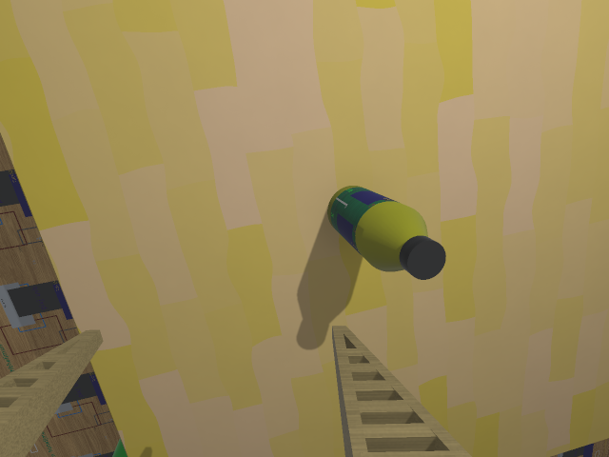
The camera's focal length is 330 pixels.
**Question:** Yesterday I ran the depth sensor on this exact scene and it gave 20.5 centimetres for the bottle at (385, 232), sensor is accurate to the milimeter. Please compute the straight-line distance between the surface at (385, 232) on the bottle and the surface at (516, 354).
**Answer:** ~31.4 centimetres

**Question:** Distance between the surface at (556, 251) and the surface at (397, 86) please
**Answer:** ~25.8 centimetres

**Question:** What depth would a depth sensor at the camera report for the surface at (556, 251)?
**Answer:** ~36.6 centimetres

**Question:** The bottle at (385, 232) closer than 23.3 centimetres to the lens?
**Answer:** Yes

